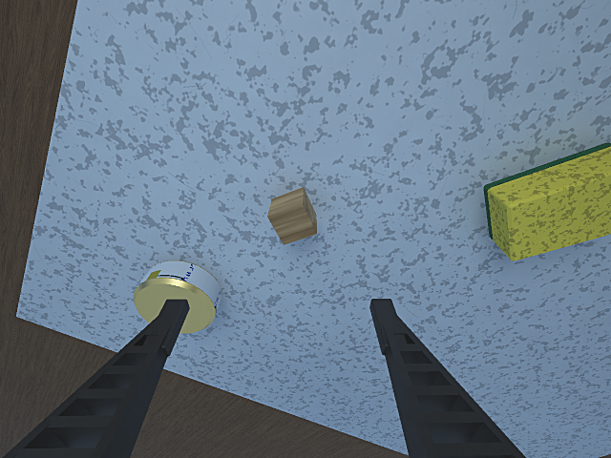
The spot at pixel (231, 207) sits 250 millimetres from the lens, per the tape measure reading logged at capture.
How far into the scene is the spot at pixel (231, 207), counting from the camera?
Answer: It's 250 millimetres away.
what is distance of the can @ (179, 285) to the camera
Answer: The depth is 260 millimetres.
